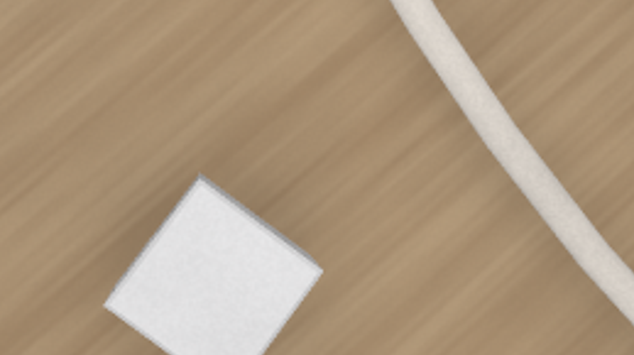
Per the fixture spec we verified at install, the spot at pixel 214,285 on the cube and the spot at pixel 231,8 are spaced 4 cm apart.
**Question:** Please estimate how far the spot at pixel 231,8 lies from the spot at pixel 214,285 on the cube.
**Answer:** You said it's 4 cm.

